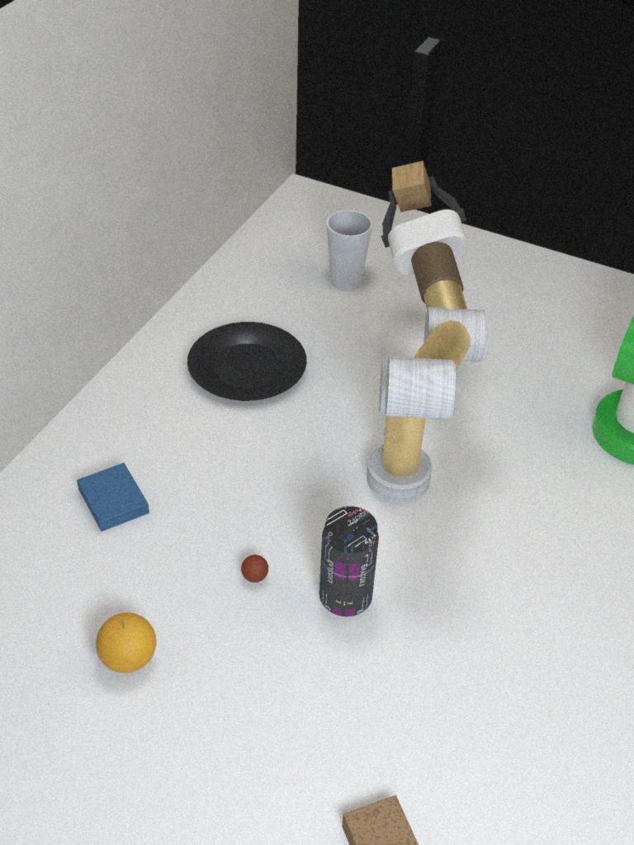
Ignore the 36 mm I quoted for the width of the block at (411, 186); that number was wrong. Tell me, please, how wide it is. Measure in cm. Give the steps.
Depth ≈ 145.6 cm
Opposite edges: (393, 191), (428, 183)
Size in pixels = sqrt((428 - 393)^2 + (191 - 183)^2) = 36 px
Focal length ≈ 1060 px
Actual size = depth * size in pixels / focal length = 145.6 * 36 / 1060 = 4.9 cm
